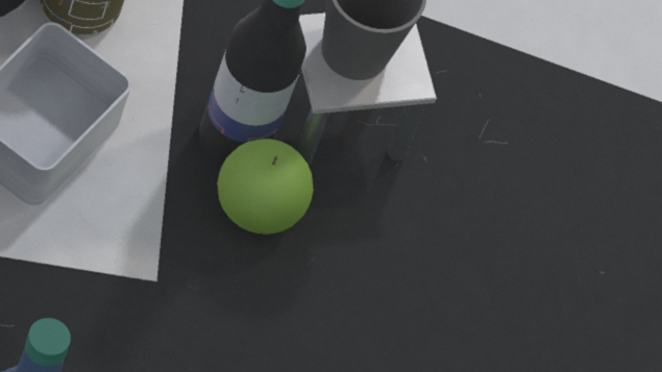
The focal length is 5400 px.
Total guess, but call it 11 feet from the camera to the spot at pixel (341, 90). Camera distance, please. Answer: approximately 13.9 feet
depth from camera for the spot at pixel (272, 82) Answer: approximately 13.7 feet
